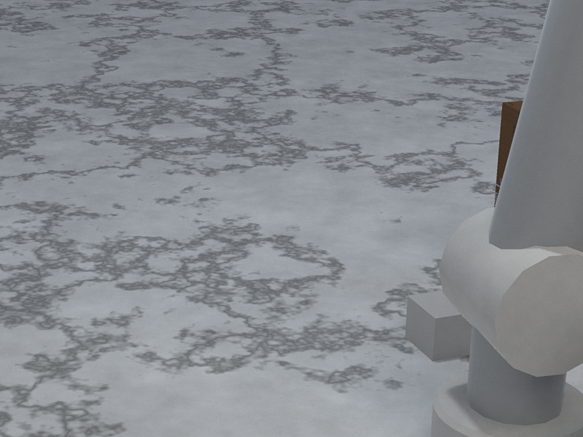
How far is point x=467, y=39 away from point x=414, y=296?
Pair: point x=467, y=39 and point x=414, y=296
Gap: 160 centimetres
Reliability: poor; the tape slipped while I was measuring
Around 128.7 centimetres
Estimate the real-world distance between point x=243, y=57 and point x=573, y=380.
Around 120 centimetres
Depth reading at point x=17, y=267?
Around 124.1 centimetres
